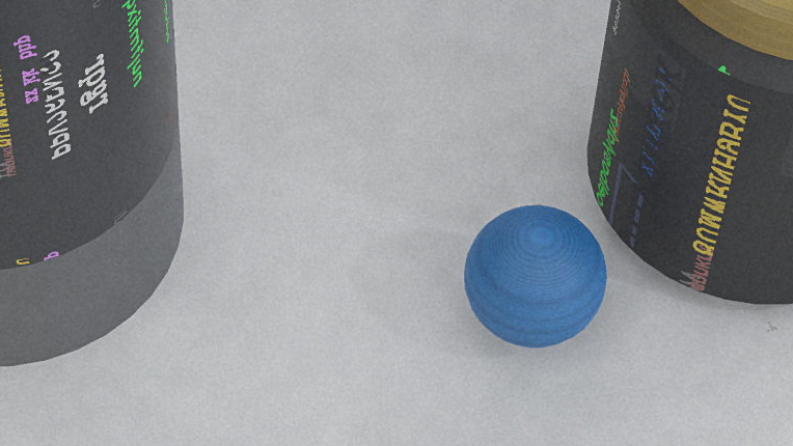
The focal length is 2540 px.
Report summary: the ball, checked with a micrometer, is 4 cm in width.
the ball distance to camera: 70.3 cm.
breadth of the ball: 4 cm.
